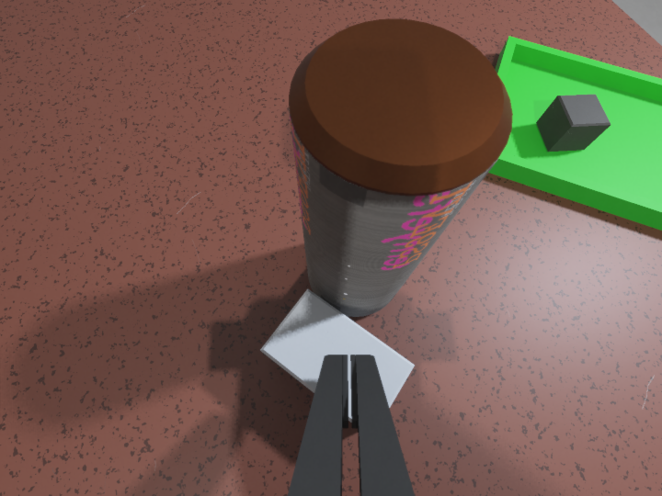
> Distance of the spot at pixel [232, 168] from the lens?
0.23 metres
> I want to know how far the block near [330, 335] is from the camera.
0.15 metres
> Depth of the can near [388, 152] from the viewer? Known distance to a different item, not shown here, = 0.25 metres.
0.07 metres
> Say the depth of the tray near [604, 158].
0.23 metres
